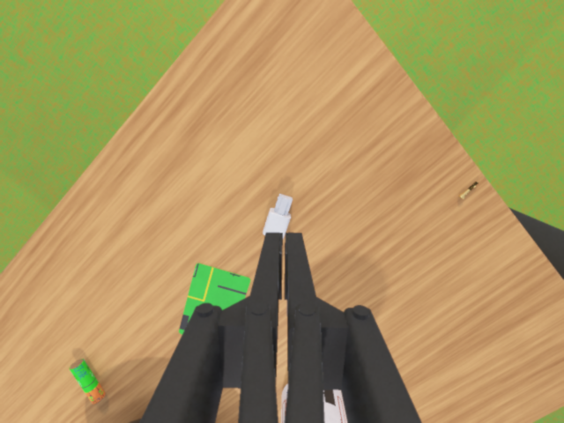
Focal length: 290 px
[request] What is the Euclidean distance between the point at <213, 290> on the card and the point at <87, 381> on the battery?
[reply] Around 6.9 in.
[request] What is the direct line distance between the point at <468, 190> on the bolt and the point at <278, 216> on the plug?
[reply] Estimated: 6.3 in.
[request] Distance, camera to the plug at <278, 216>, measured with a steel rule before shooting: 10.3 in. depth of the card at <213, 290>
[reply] It's 12 in away.
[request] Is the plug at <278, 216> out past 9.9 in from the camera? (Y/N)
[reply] Y
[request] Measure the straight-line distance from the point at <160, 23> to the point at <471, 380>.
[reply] It comes to 45.8 in.
